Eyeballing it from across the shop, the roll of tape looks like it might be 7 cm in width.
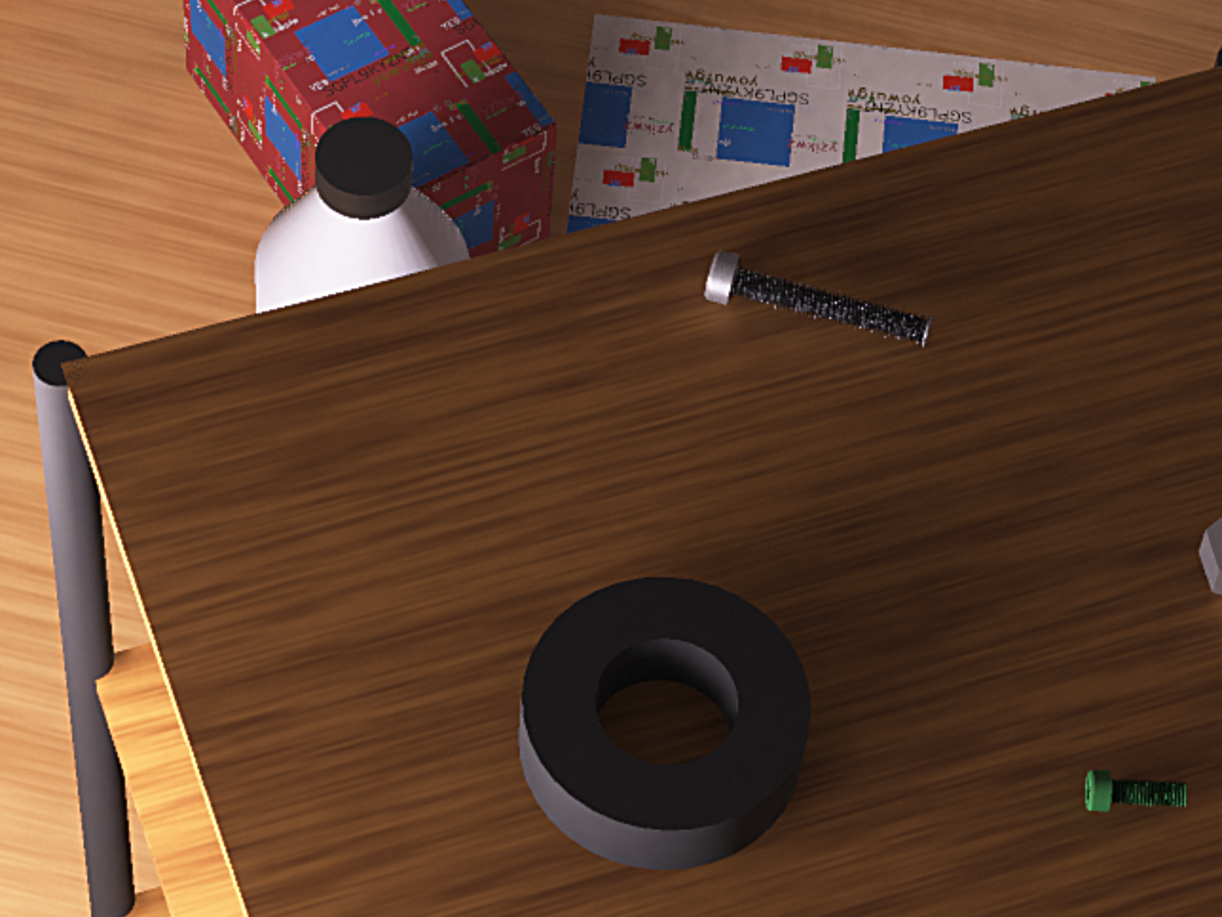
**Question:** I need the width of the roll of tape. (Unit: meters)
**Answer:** 0.064

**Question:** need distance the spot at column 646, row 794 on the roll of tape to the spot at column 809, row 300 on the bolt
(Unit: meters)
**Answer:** 0.145

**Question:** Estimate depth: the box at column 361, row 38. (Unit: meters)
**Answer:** 1.539

